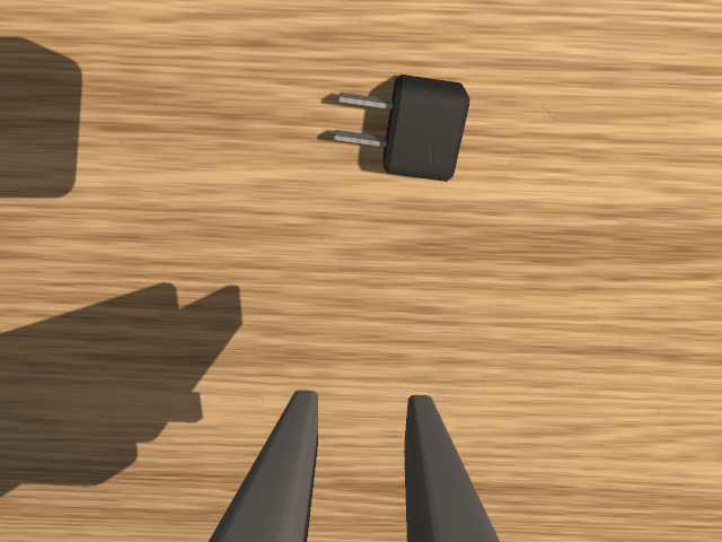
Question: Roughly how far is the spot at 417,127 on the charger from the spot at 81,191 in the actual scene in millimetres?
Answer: 127 mm

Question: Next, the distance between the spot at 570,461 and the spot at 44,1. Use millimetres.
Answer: 281 mm

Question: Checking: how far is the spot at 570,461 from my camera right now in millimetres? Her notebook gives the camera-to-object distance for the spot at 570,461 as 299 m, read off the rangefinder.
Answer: It looks closer to 299 mm, so I'd double-check that 299 m.

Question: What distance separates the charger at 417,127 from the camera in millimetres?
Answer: 202 mm

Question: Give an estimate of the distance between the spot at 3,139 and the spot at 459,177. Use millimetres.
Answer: 163 mm

